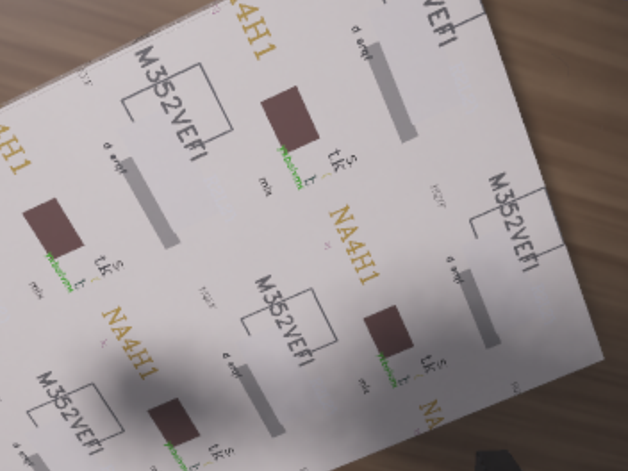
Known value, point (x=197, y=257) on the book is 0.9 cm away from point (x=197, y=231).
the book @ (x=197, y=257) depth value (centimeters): 25.2
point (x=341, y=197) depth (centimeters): 24.9
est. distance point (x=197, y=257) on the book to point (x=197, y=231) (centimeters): 0.9
